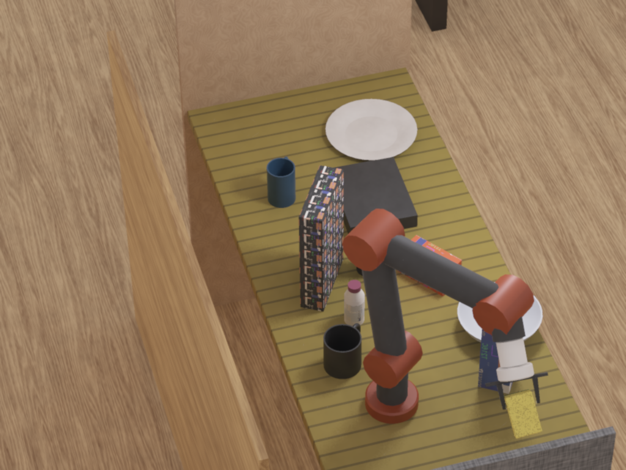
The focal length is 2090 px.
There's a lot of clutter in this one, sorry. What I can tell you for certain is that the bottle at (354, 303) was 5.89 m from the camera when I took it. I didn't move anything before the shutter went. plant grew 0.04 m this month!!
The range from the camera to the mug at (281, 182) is 6.23 m.
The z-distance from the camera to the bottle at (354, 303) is 5.89 m.
